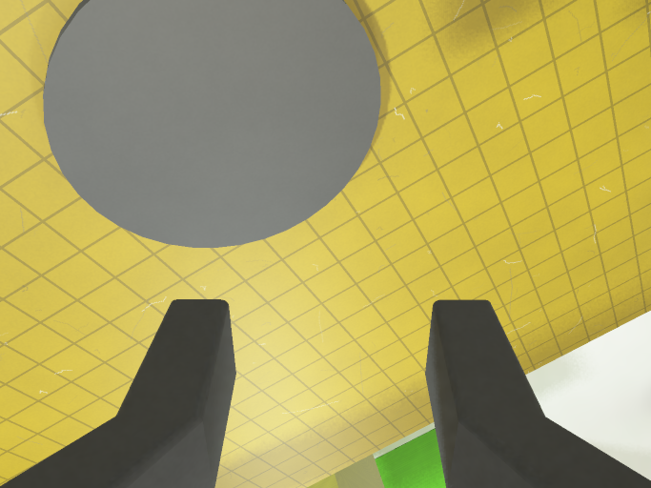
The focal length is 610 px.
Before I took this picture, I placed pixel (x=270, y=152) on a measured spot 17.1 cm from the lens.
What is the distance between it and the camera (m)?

0.171 metres, going by the figure you gave.

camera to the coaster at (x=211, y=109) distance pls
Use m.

Depth: 0.157 metres.

